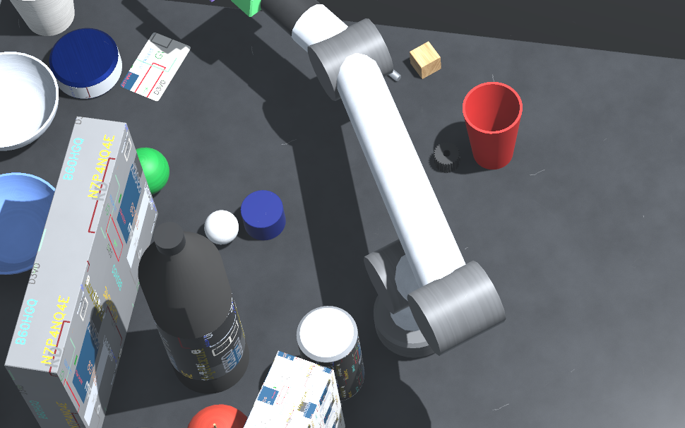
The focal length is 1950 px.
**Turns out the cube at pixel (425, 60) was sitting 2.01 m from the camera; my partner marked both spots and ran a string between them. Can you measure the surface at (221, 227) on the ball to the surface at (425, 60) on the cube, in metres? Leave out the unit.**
0.28

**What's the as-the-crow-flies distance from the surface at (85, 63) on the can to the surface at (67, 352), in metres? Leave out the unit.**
0.41

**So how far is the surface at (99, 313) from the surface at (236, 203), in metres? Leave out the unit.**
0.23

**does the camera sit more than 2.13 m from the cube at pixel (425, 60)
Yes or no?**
No

